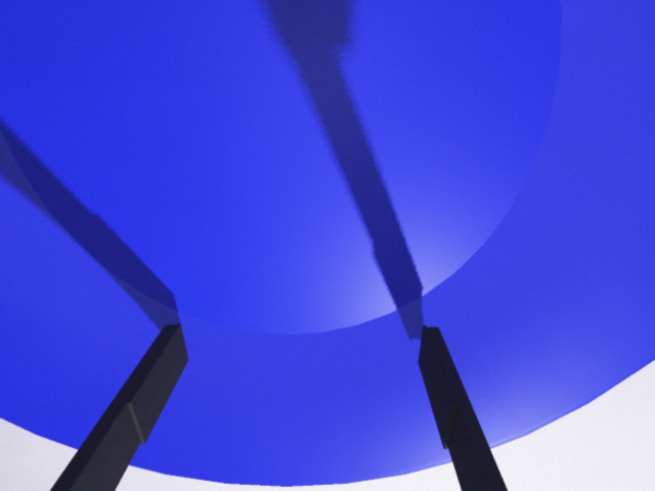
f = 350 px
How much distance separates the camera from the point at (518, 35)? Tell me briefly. Around 80 mm.
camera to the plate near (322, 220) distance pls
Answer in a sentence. I'd say 100 mm.
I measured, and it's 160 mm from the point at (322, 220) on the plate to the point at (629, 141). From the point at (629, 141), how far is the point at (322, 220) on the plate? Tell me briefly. Using the given value, 160 mm.
